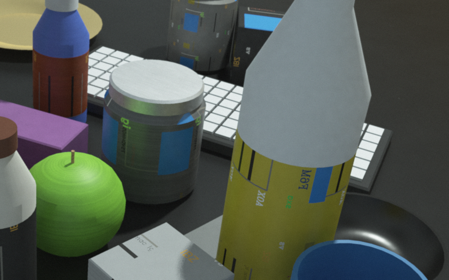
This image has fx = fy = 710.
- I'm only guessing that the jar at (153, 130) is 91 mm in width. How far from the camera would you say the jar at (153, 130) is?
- 568 mm.
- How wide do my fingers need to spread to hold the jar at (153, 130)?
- 83 mm.
